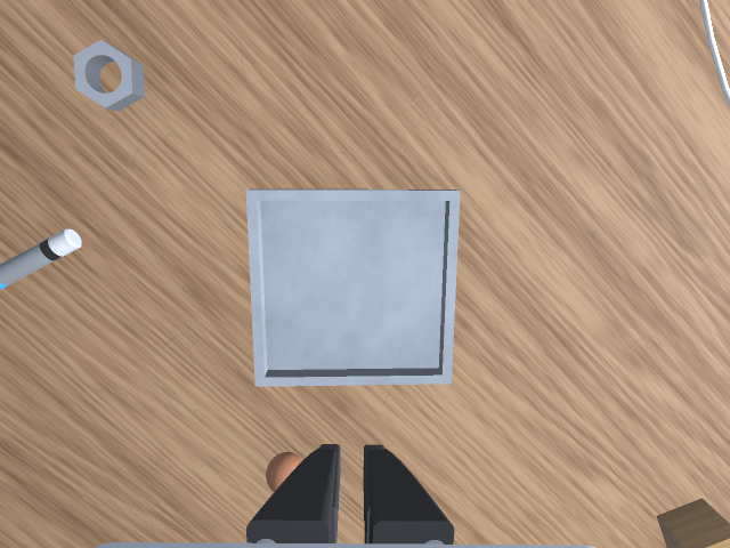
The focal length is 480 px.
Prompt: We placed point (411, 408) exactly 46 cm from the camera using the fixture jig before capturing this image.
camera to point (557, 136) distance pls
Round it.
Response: About 41 cm

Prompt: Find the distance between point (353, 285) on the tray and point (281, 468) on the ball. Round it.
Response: About 18 cm

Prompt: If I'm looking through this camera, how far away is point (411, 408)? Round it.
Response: 46 cm

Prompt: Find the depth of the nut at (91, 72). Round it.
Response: About 37 cm

